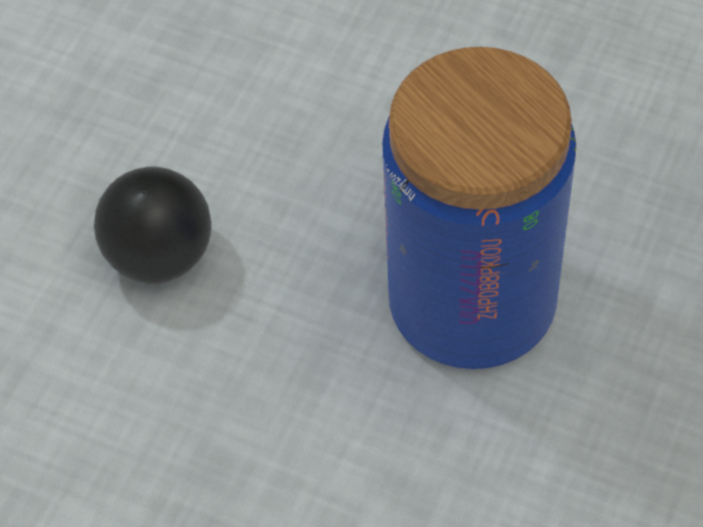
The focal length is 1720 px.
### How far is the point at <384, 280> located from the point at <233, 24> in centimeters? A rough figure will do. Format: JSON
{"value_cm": 18}

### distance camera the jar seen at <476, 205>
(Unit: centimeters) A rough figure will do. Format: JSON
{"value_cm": 70}

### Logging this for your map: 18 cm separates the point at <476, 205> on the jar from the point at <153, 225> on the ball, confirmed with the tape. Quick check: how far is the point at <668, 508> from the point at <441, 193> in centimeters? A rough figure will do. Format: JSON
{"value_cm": 19}

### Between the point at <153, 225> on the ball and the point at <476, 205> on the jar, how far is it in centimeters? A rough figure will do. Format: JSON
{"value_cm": 18}

